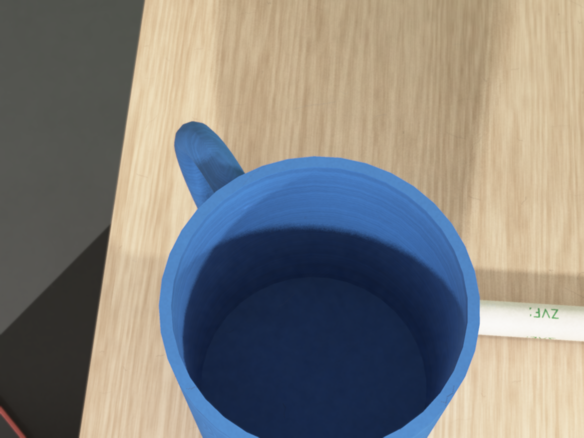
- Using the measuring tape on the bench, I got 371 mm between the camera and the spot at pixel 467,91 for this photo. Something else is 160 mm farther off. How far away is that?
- 531 mm
